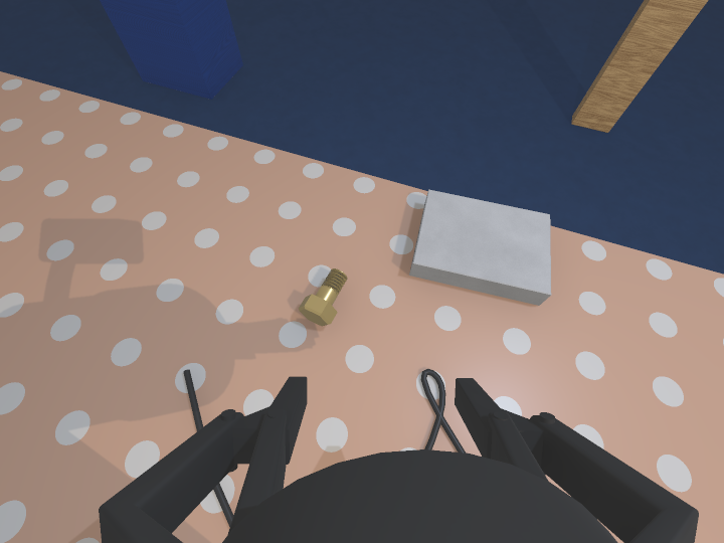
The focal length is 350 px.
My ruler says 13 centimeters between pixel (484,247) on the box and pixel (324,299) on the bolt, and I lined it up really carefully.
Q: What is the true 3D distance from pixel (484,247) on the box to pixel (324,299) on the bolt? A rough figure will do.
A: 13 centimeters
